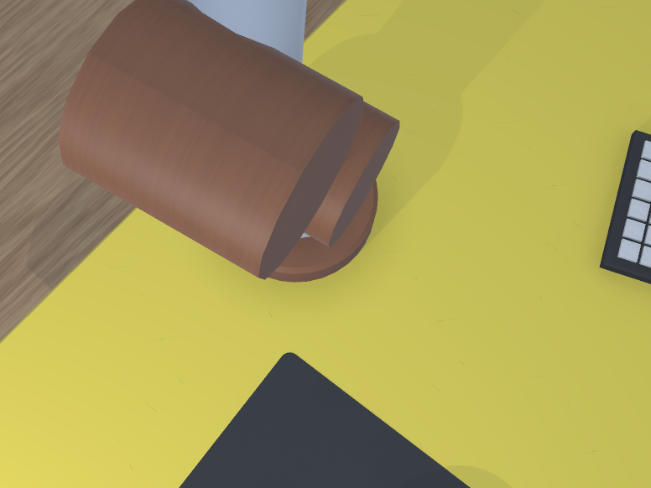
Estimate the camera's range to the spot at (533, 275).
759 mm
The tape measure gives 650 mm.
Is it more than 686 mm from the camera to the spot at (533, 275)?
No
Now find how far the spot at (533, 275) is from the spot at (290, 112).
356 mm
